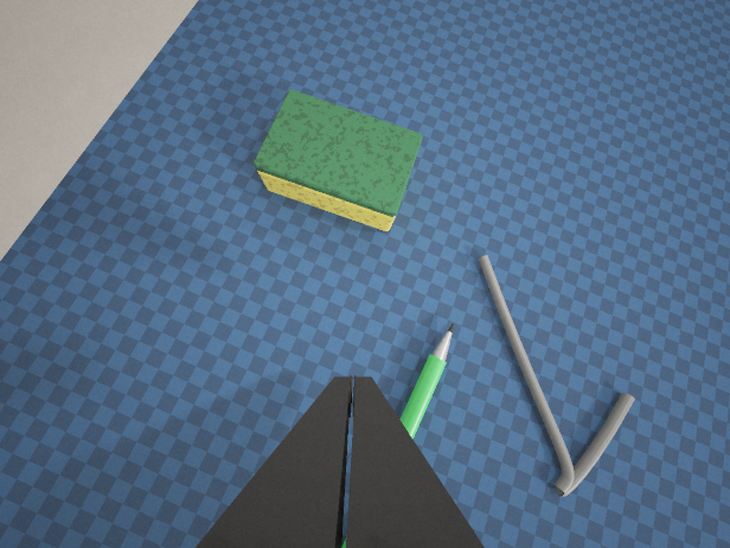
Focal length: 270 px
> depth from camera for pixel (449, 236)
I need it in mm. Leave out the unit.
188
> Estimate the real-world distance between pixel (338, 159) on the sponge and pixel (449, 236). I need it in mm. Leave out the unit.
90
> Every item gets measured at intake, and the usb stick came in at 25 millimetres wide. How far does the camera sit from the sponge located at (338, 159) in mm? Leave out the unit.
160
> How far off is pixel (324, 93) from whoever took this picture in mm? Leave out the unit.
205
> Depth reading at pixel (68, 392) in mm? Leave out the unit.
151
